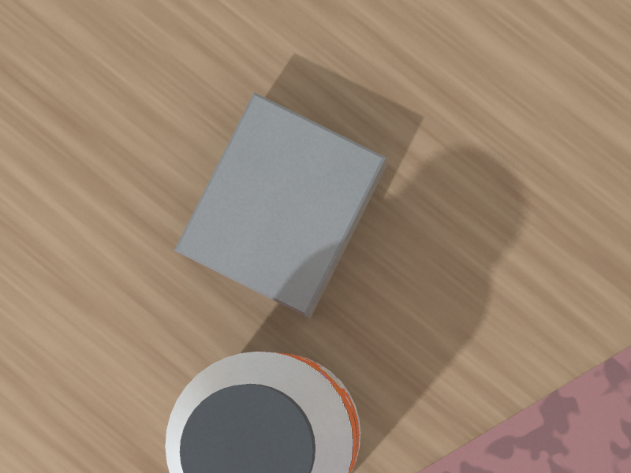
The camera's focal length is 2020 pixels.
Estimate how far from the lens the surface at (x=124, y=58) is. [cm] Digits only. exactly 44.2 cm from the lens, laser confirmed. 44.2
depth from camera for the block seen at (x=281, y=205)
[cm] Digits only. 41.9
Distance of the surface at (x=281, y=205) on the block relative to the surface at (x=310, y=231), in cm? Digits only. 0.8
